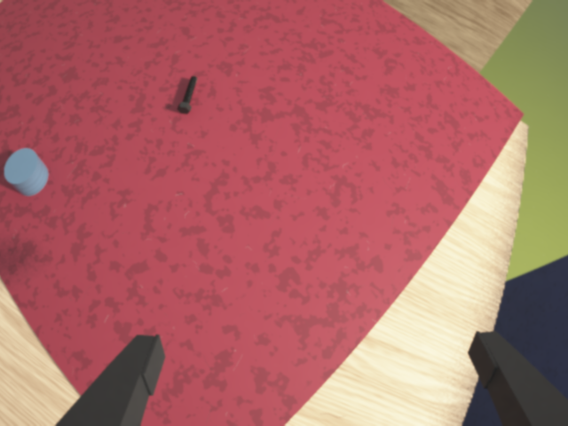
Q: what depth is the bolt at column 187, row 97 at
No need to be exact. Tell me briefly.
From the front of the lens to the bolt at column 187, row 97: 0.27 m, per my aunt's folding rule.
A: The bolt at column 187, row 97 sits 0.27 m from the camera.
